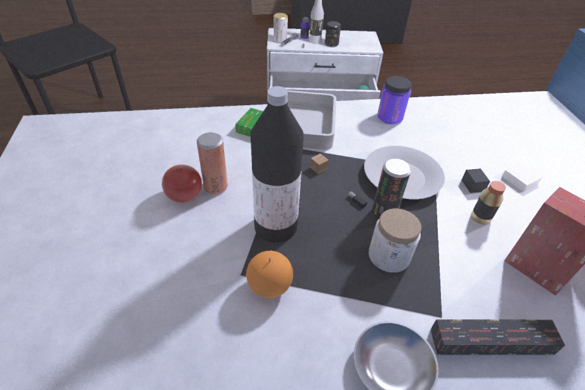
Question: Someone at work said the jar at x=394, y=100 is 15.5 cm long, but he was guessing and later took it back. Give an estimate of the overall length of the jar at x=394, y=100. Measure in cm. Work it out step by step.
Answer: Depth: about 107.8 cm
Opposite edges: (387, 123), (400, 76)
Span in pixels = sqrt((400 - 387)^2 + (123 - 76)^2) = 49 px
Focal length: about 410 px
True span = depth * span in pixels / focal length = 107.8 * 49 / 410 = 12.9 cm
